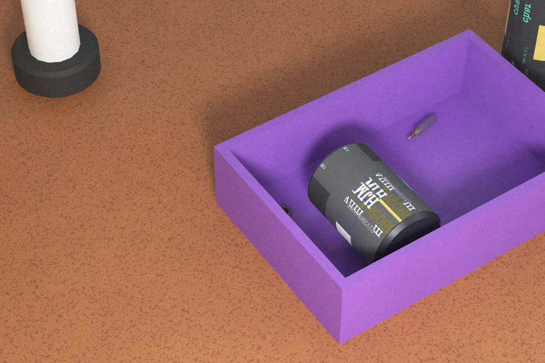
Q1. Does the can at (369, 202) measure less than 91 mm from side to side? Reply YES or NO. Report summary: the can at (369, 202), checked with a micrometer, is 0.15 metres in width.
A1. NO

